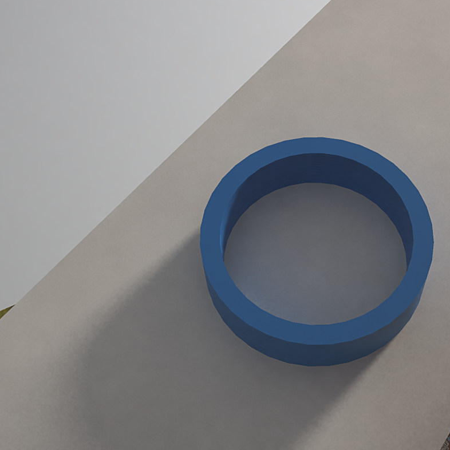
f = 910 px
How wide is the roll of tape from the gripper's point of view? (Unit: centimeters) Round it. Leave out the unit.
9
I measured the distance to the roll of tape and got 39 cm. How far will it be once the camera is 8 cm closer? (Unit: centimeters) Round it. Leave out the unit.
31
